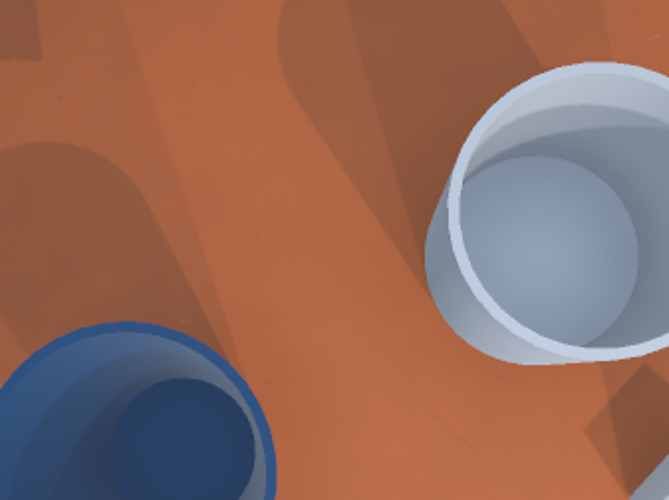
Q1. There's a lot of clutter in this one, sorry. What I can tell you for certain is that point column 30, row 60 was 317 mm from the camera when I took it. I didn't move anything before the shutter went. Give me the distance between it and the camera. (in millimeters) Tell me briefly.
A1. The camera depth at point column 30, row 60 is 317 mm.

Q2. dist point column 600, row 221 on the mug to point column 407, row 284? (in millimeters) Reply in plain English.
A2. Straight-line distance, point column 600, row 221 on the mug to point column 407, row 284: 64 mm.

